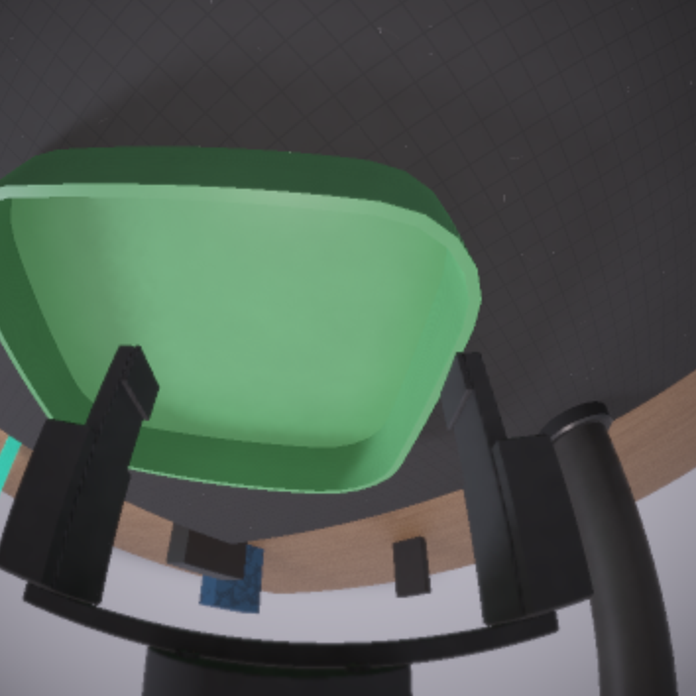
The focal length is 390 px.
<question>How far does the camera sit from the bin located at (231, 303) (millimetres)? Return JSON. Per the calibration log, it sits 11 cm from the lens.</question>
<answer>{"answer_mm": 110}</answer>
